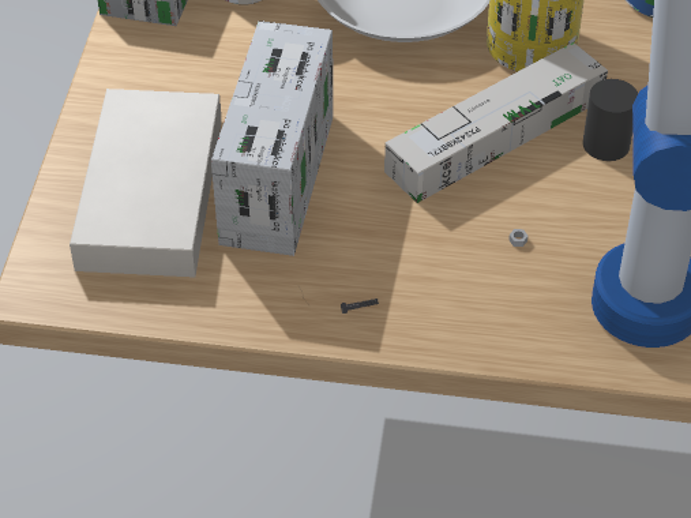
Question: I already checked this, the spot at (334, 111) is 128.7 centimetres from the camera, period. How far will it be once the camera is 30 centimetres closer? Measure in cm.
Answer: 98.7 centimetres

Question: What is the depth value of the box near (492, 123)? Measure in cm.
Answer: around 123.1 centimetres

